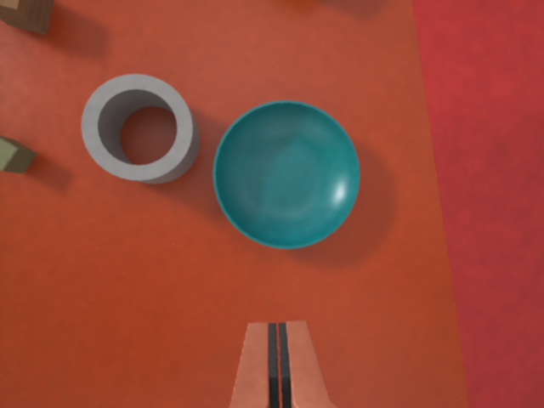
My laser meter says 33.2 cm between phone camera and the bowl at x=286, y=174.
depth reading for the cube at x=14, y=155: 28 cm
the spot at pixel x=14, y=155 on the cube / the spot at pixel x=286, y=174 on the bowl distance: 28.7 cm
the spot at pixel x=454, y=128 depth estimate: 100.9 cm
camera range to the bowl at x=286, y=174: 33.2 cm
